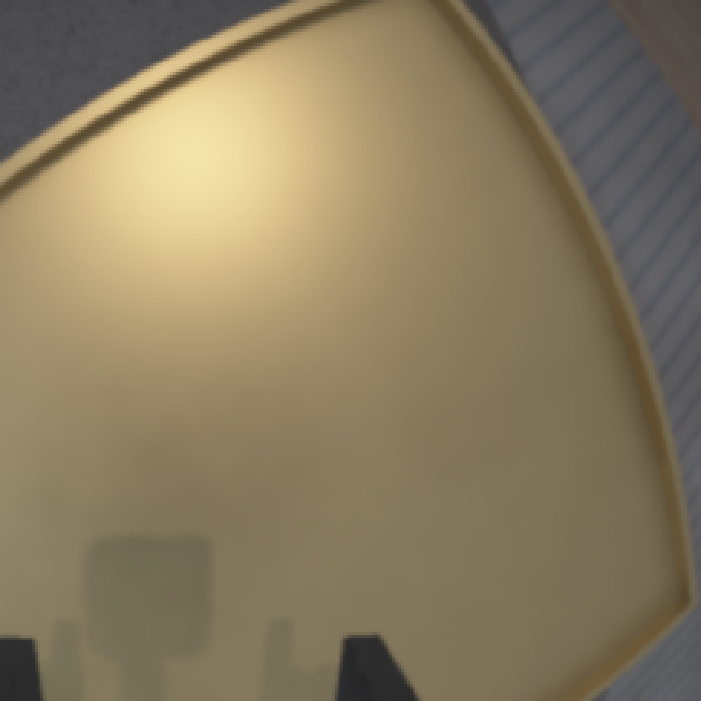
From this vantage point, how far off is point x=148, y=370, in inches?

It's 5.7 inches away.

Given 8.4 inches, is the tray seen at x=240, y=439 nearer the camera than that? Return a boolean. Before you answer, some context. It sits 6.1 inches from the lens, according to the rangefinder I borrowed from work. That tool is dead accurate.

true

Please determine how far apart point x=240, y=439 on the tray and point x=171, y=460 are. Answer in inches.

I get 0.8 inches.

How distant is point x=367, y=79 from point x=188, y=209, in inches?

I get 2.8 inches.

